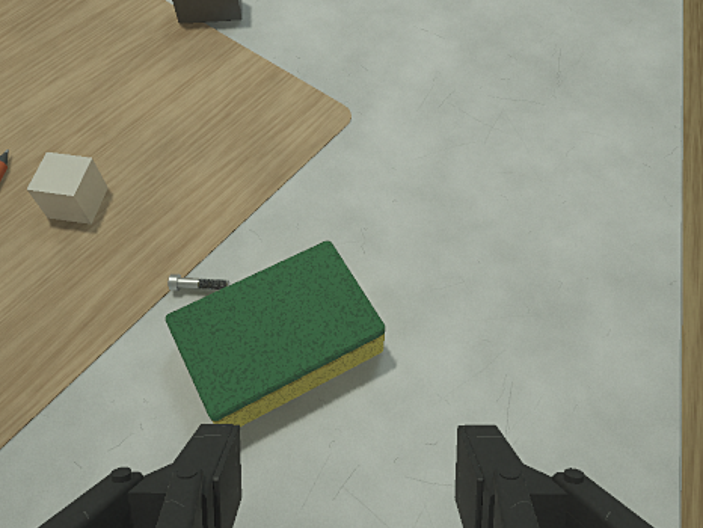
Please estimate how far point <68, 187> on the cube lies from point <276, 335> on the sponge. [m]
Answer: 0.152 meters.
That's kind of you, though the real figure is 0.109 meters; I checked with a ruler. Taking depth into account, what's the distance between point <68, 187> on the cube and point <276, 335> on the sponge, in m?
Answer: 0.109 meters.
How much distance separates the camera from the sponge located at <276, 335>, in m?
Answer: 0.223 meters.
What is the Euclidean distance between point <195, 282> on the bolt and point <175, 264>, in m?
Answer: 0.016 meters.
